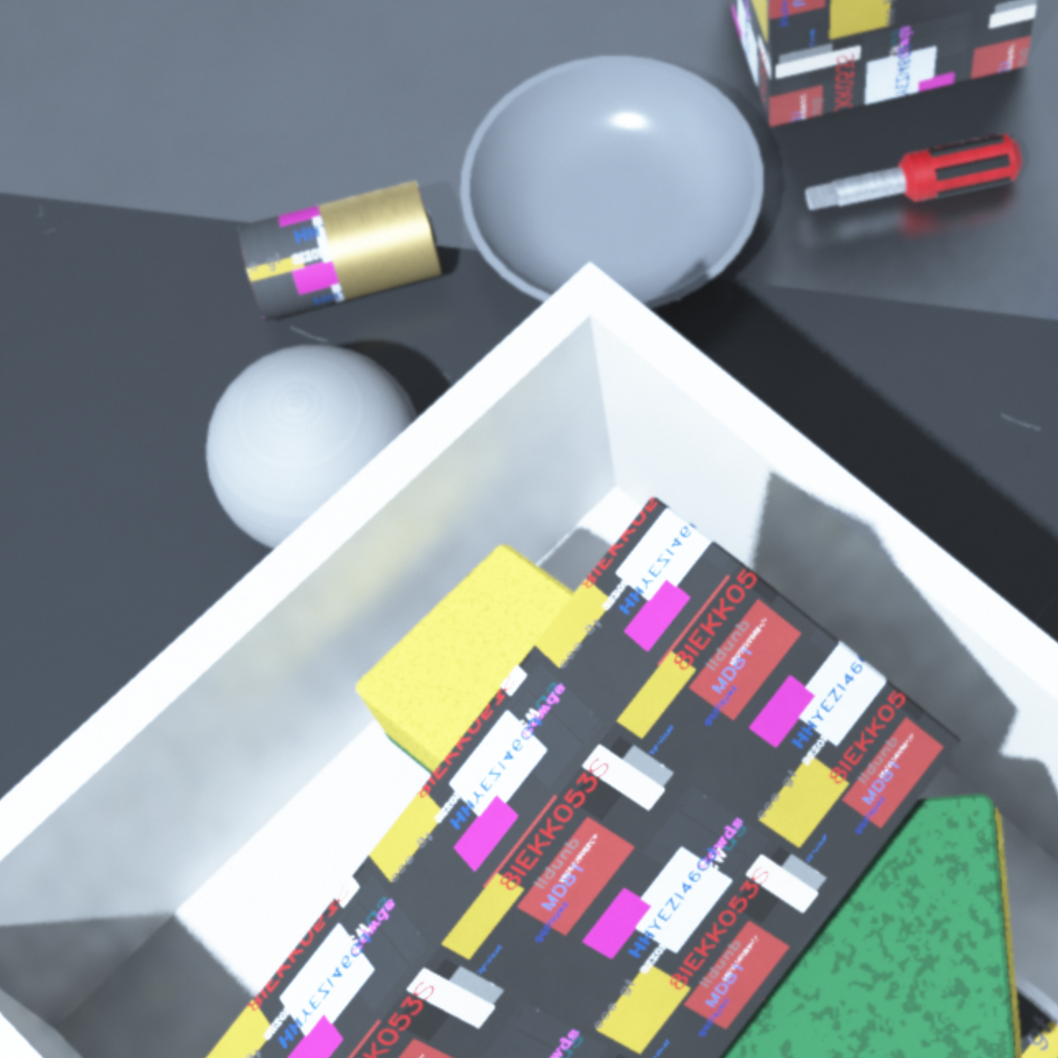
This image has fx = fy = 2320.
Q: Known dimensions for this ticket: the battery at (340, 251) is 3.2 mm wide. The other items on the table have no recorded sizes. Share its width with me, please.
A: 3.2 mm can't be right. It looks like about 3.2 cm.
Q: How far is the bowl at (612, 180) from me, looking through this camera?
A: 80.8 cm
